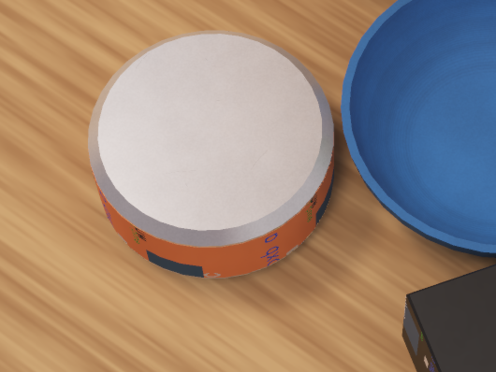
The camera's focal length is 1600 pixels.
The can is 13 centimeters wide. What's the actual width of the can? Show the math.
True size = 13.0 cm (as stated)
There's nothing to calculate: the width is 13.0 cm.
